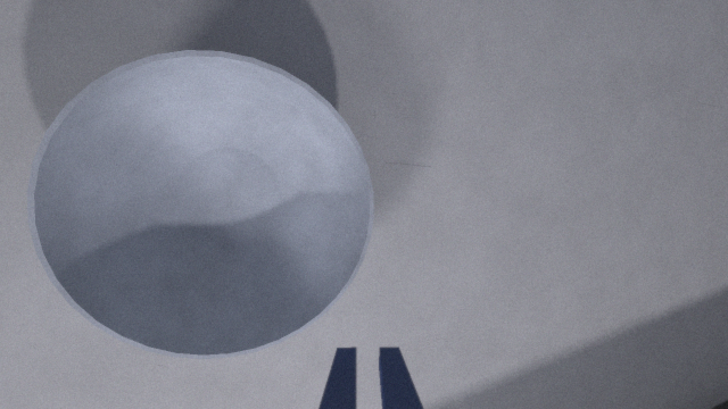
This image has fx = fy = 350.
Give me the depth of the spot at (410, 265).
Around 33.2 cm.
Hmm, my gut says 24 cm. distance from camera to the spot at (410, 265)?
Looks like 33.2 cm.
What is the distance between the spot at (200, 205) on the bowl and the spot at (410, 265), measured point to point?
Estimated: 19.1 cm.
